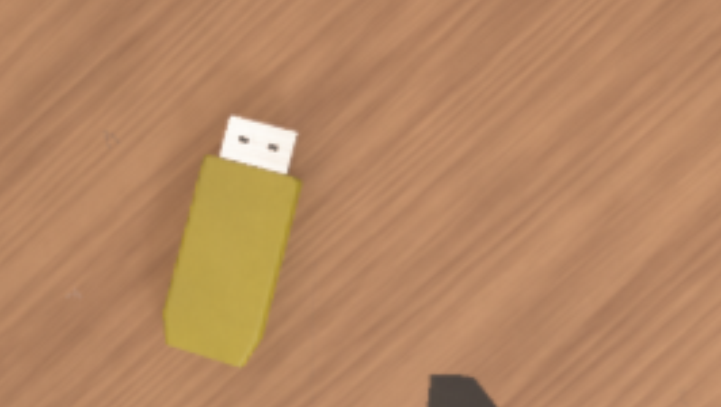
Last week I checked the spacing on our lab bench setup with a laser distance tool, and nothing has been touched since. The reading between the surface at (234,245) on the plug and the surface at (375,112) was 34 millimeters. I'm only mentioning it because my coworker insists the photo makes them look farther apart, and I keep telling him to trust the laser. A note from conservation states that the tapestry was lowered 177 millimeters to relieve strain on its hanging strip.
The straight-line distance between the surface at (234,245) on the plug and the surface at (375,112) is 34 millimeters.
